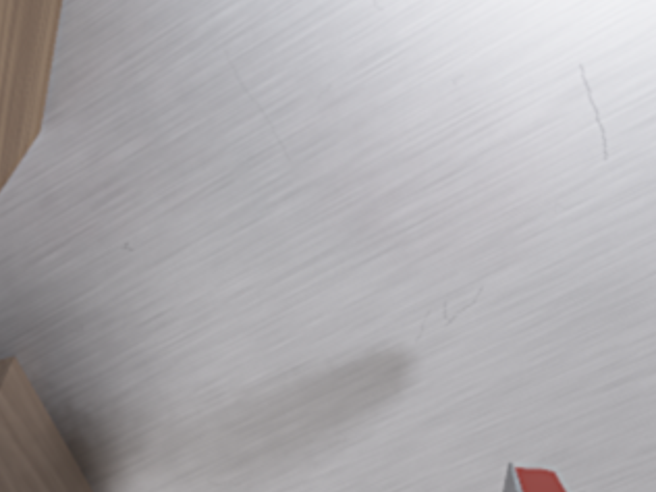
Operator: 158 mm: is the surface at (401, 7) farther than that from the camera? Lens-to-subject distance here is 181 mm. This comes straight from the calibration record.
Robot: Yep.
